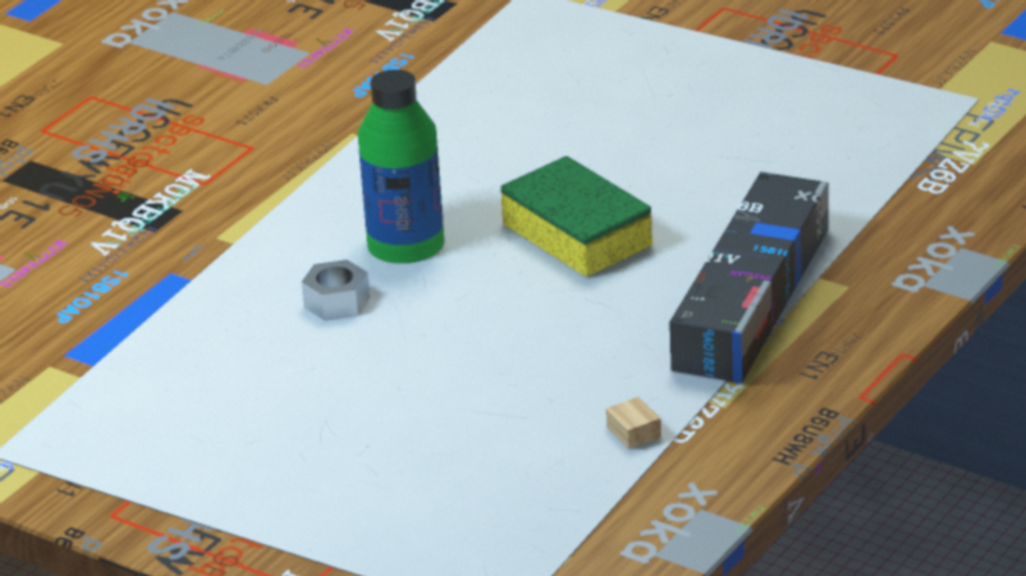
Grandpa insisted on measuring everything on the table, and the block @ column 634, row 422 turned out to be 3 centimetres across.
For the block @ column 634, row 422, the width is 3 centimetres.
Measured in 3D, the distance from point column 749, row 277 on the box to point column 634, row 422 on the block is 14 centimetres.
